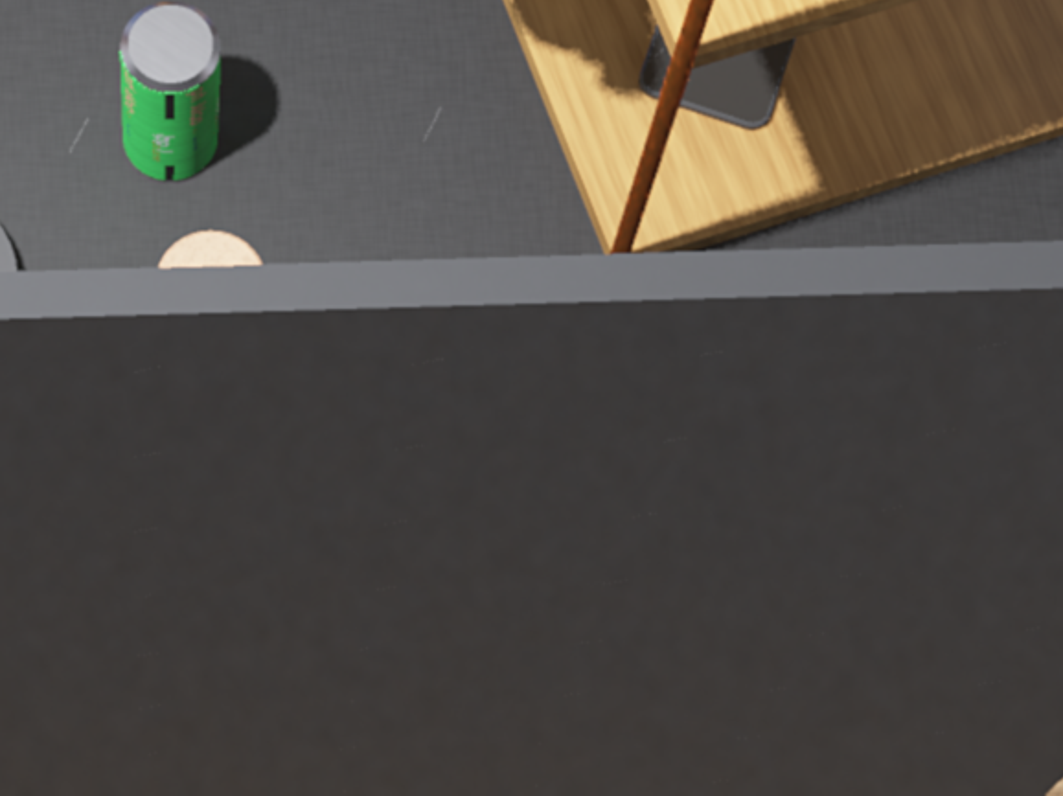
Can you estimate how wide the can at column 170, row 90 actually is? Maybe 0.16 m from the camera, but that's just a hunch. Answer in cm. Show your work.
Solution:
Depth: about 197.0 cm
Endpoints: (122, 90), (217, 90)
Apparent size = 217 - 122 = 95 px
Focal length: about 3700 px
Real size = depth * apparent size / focal length = 197.0 * 95 / 3700 = 5.1 cm
